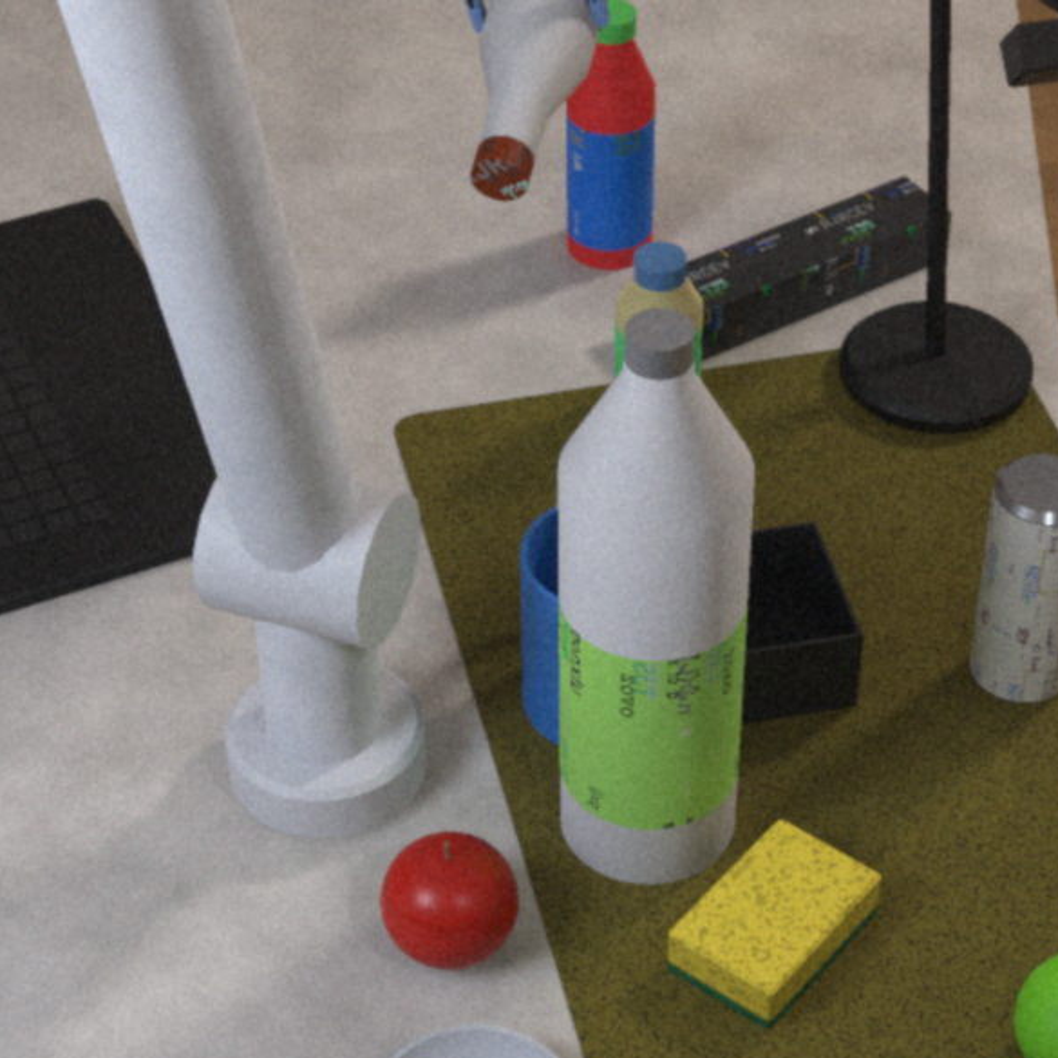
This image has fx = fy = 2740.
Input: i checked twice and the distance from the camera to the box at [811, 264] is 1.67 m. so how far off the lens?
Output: No need to estimate: it's 1.67 m.
